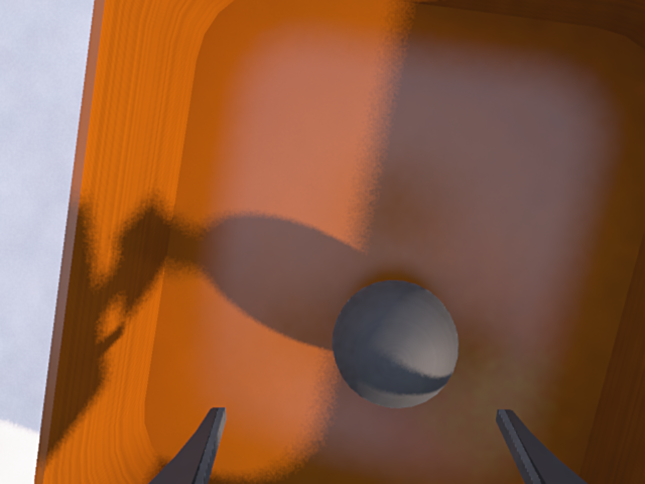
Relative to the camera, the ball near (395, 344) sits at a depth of 5.5 in.
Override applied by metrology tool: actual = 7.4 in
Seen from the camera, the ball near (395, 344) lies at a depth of 7.4 in.
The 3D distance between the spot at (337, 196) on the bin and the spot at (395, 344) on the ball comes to 3.5 in.
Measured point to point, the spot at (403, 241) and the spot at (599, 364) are 4.5 in apart.
